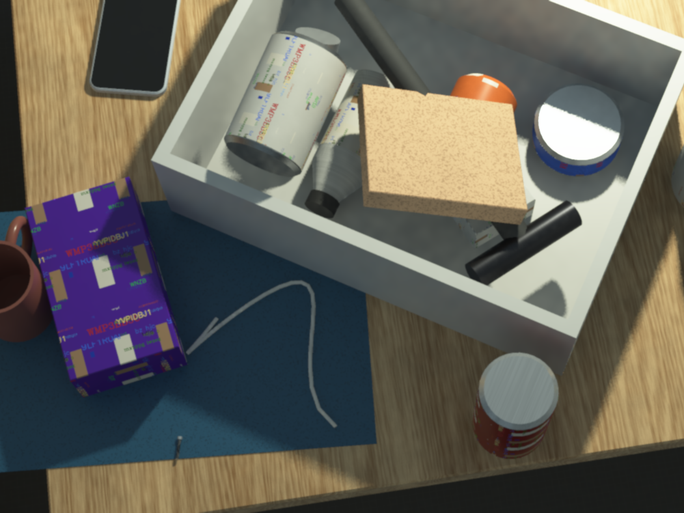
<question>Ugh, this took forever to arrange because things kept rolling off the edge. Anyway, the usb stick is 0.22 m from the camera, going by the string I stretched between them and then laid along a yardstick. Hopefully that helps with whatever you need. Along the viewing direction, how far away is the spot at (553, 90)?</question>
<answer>Roughly 1.4 m from the viewpoint.</answer>
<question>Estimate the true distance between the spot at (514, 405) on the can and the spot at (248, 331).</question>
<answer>About 0.28 m apart.</answer>
